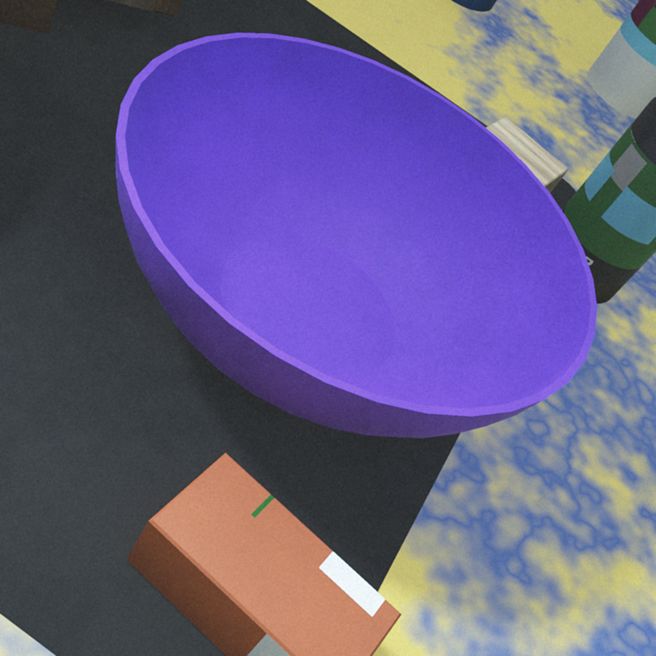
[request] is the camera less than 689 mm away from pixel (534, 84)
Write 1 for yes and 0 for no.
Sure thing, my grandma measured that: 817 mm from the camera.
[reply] 0
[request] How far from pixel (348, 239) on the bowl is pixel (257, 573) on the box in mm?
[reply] The straight-line distance between pixel (257, 573) on the box and pixel (348, 239) on the bowl is 251 mm.
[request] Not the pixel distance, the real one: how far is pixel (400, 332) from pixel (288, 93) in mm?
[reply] Measured in 3D, the distance from pixel (400, 332) to pixel (288, 93) is 153 mm.
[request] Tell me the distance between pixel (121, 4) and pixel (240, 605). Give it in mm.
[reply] Measured in 3D, the distance from pixel (121, 4) to pixel (240, 605) is 445 mm.
